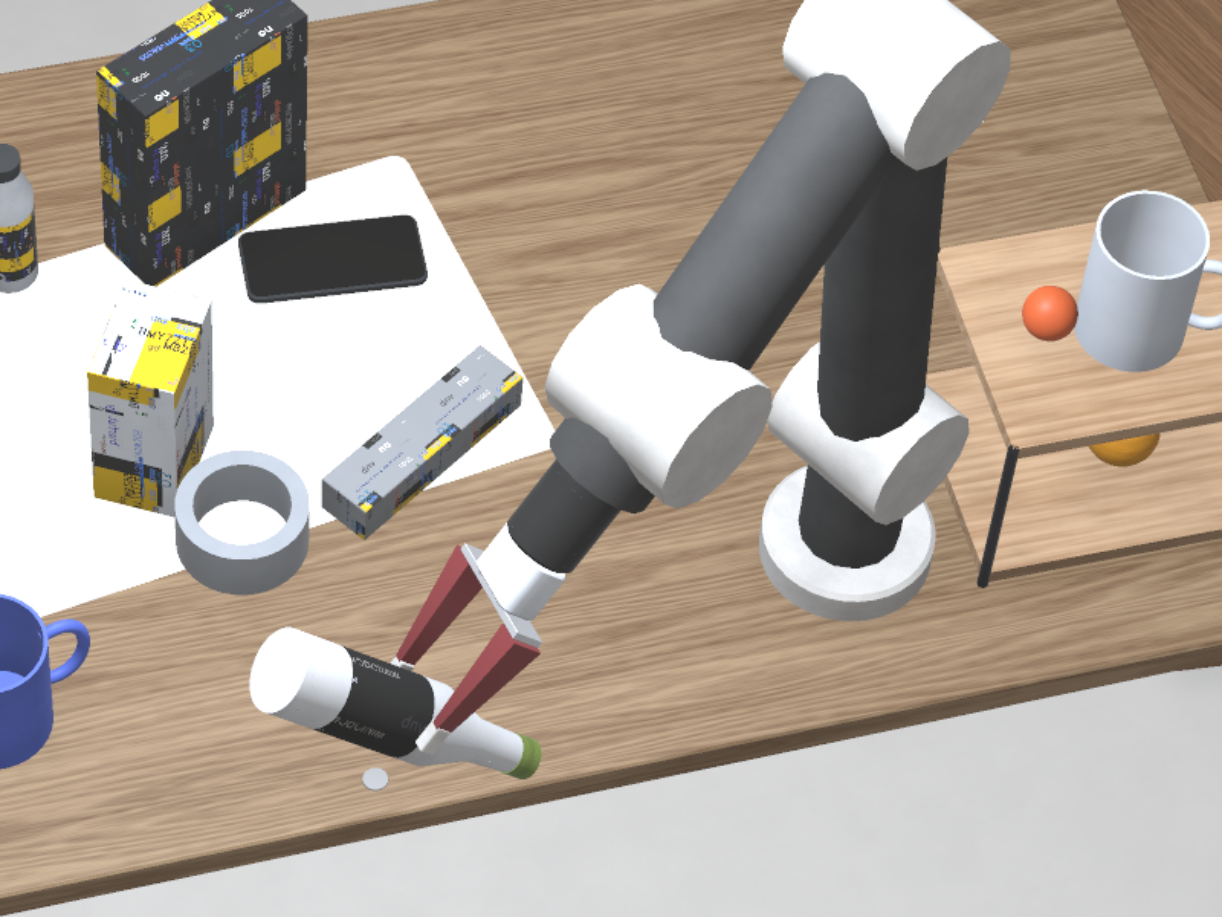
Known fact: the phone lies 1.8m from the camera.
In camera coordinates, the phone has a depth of 1.8m.
